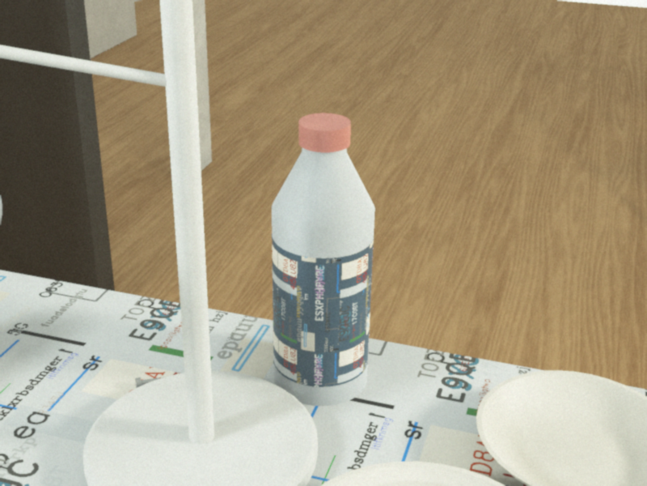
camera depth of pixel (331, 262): 526 mm
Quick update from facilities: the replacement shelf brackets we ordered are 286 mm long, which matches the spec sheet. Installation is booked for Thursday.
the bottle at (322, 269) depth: 528 mm
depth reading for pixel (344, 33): 3765 mm
